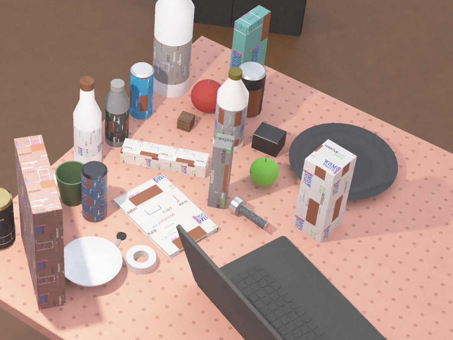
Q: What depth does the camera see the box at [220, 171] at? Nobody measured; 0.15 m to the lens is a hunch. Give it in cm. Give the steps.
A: Actual size ≈ 4.2 cm
Endpoints: (210, 170), (230, 172)
Apparent size = √((230 − 210)² + (172 − 170)²) = 20 px
Focal length ≈ 1090 px
Depth = focal length × actual size / apparent size = 1090 × 4.2 / 20 = 228.9 cm
